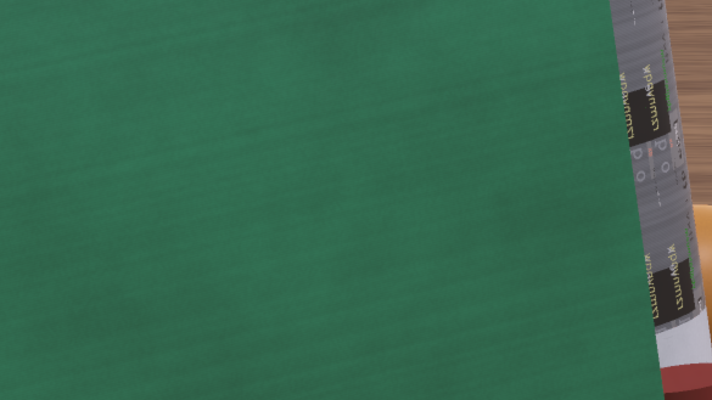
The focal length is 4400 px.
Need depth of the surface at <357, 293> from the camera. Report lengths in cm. around 98 cm
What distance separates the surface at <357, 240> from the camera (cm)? around 97.8 cm
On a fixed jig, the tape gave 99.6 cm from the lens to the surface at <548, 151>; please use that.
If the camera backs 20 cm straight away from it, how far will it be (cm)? 119.6 cm
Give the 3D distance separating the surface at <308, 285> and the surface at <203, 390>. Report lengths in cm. around 3.4 cm
